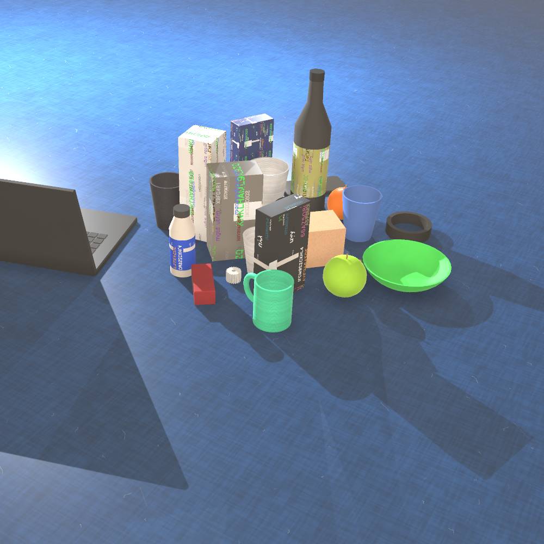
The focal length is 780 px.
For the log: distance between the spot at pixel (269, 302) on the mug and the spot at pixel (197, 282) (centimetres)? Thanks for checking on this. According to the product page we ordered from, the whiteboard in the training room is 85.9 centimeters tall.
16.4
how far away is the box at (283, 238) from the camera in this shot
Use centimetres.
133.4
